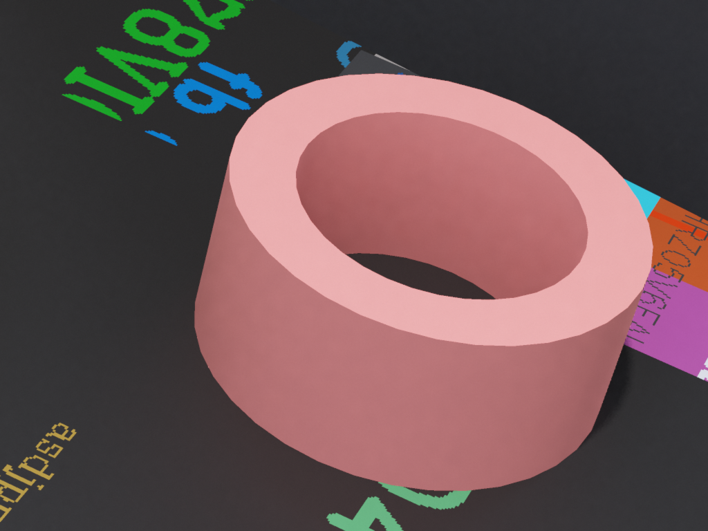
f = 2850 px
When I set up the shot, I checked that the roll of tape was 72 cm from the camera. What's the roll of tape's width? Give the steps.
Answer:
Distance from the camera ≈ 72.0 cm (your figure)
Endpoints: (217, 210), (618, 355)
Span in the image = √((618 - 217)² + (355 - 210)²) = 426 px
Real span = distance from the camera · span in the image / focal length = 72.0 · 426 / 2850 = 10.8 cm
